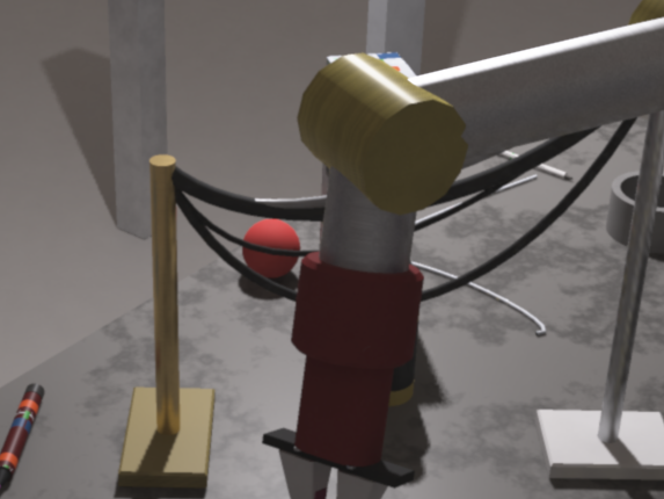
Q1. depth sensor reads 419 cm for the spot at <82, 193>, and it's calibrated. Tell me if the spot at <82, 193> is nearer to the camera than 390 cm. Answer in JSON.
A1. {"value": false}

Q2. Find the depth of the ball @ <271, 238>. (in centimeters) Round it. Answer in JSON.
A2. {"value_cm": 162}

